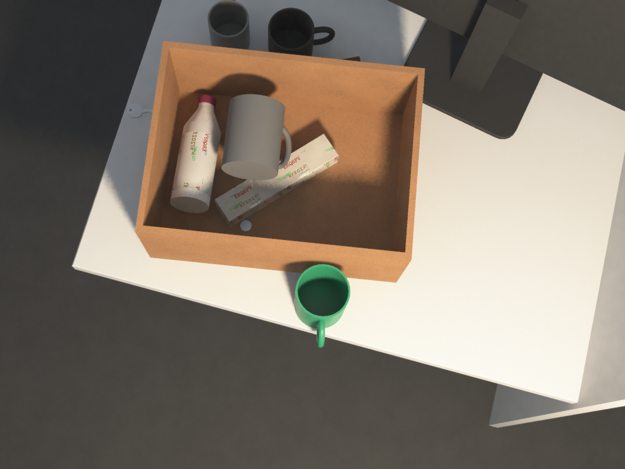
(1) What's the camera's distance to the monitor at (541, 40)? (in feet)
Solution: 4.5 ft
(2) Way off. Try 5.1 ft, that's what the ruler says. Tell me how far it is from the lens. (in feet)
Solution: 5.1 ft
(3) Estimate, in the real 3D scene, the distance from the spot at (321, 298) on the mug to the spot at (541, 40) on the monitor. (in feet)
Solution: 1.9 ft
